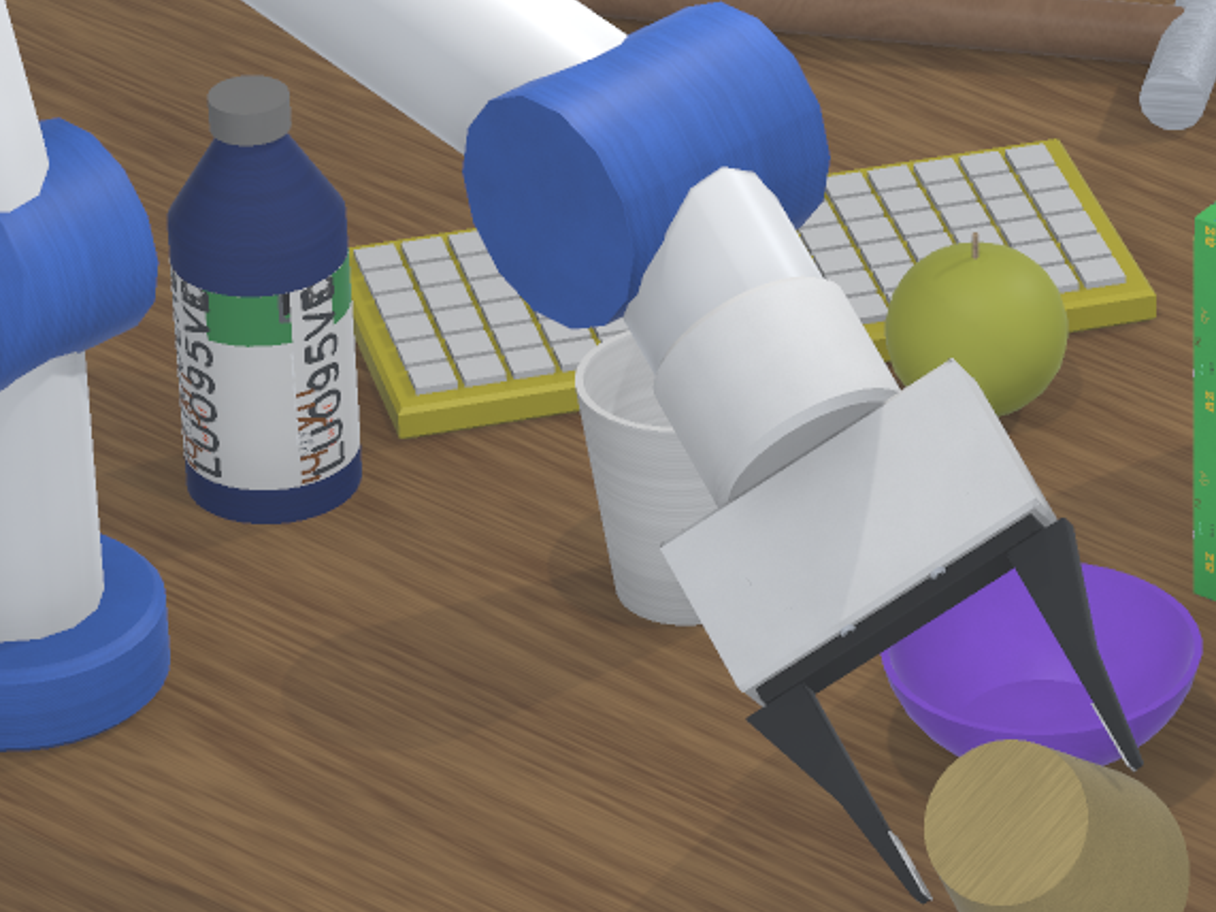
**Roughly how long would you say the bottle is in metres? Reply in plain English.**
Along its longest axis, the bottle measures 0.17 metres.

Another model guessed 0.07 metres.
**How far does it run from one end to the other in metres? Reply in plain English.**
The span of the bottle along its longest direction is 0.17 metres.

